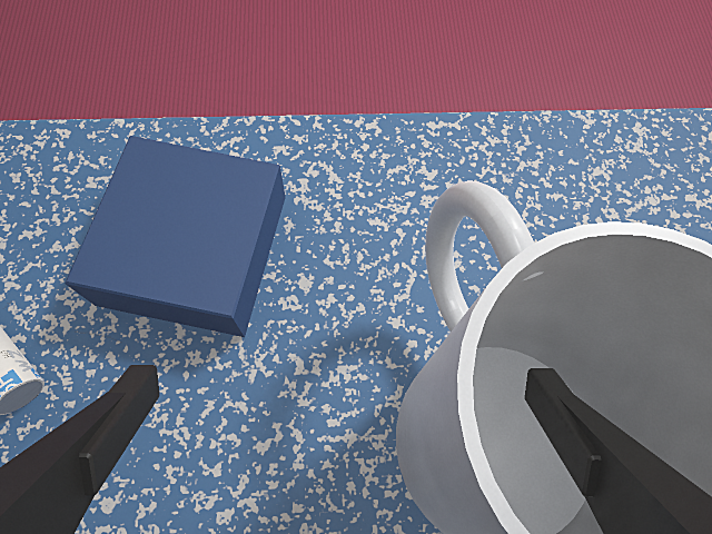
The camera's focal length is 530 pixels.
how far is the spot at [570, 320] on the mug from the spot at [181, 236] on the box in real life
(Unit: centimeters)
14 cm
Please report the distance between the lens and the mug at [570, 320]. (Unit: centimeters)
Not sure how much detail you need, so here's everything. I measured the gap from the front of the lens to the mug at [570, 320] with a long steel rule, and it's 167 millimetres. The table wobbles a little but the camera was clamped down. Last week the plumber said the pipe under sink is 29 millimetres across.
16.7 cm
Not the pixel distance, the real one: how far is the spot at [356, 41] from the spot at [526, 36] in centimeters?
35.6 cm
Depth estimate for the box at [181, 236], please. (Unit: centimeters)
19.7 cm
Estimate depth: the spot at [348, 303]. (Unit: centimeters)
21.9 cm
